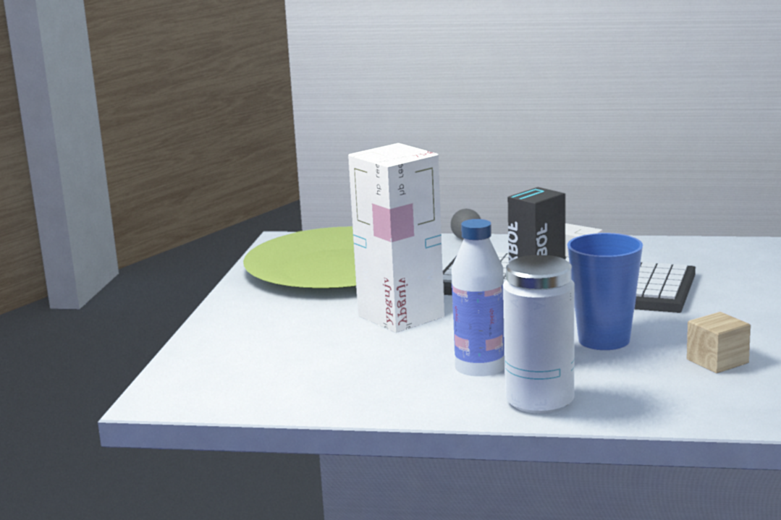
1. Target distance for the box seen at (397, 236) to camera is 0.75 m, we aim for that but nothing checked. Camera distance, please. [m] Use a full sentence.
The box seen at (397, 236) sits 1.41 m from the camera.
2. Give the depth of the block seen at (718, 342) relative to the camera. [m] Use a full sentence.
Measured from the camera, the block seen at (718, 342) is 1.3 m away.
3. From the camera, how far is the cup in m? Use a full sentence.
Measured from the camera, the cup is 1.35 m away.
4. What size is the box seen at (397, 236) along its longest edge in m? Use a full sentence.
The longest visible dimension of the box seen at (397, 236) is 0.21 m.
